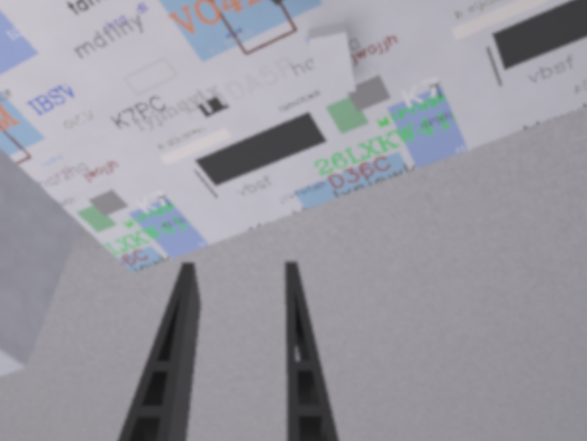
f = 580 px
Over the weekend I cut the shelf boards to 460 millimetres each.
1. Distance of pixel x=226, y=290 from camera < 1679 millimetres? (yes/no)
no
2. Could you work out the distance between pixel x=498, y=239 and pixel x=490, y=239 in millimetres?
25
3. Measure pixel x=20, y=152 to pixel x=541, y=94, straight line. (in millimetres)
584
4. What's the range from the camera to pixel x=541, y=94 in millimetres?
613
